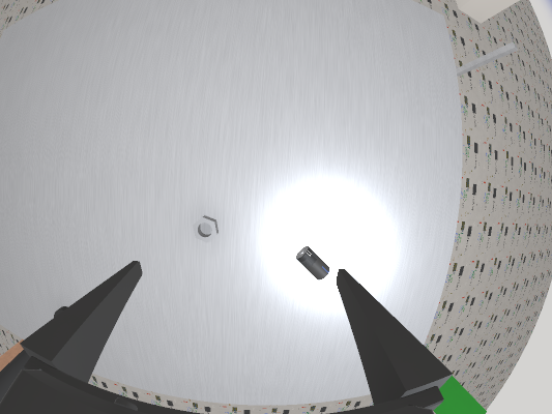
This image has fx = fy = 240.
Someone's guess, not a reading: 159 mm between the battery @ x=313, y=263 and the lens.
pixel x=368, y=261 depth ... 374 mm
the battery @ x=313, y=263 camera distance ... 337 mm
